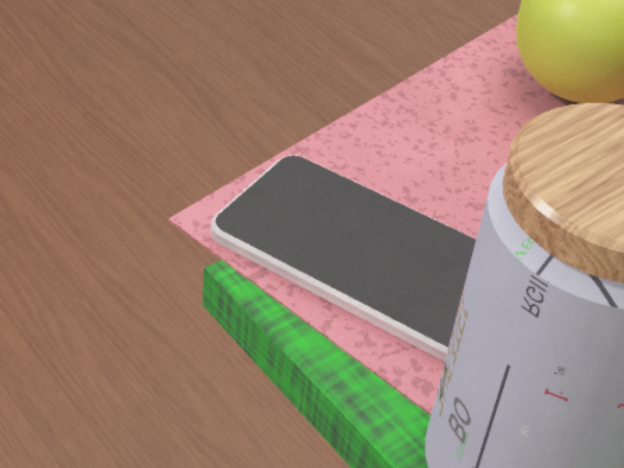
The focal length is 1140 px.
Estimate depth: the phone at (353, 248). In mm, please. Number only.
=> 517
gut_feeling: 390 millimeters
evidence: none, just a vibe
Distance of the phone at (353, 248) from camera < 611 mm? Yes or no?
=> yes
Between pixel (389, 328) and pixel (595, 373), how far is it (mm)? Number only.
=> 150
